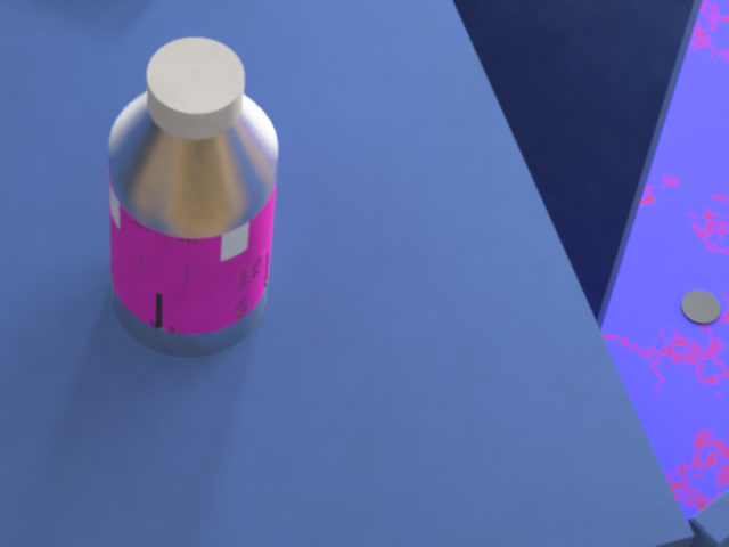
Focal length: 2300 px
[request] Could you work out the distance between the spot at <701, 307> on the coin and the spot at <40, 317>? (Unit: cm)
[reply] Approx. 63.6 centimeters
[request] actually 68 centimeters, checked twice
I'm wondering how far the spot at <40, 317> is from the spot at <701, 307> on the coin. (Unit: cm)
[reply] 68 centimeters
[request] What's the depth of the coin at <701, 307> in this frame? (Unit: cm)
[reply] Approx. 144.4 centimeters
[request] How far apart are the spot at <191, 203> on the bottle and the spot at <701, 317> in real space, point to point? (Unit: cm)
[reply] Approx. 72.4 centimeters
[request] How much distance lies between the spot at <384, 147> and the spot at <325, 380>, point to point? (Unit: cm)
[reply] Approx. 11.1 centimeters
